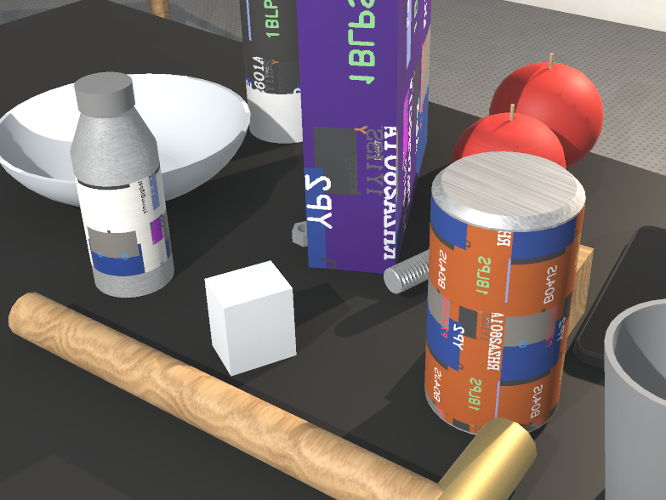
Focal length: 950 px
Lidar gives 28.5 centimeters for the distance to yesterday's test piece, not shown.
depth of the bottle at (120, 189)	51.3 centimeters
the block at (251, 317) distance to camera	47.7 centimeters
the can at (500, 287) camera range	39.5 centimeters
